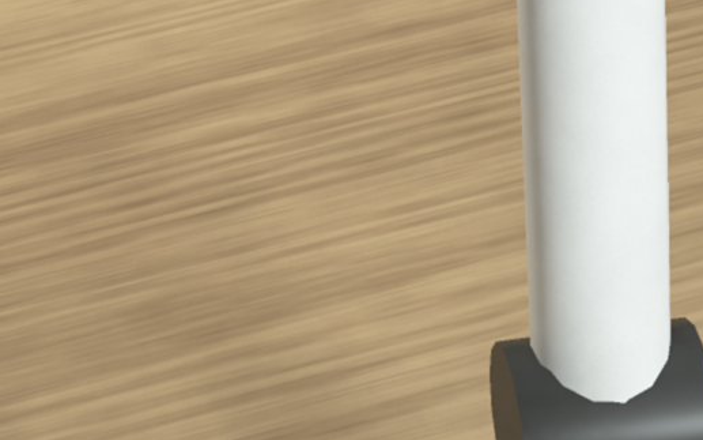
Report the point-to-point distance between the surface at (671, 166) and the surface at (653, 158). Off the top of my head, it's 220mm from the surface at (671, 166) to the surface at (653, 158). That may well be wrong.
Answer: 388mm.
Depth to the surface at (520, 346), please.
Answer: 942mm.
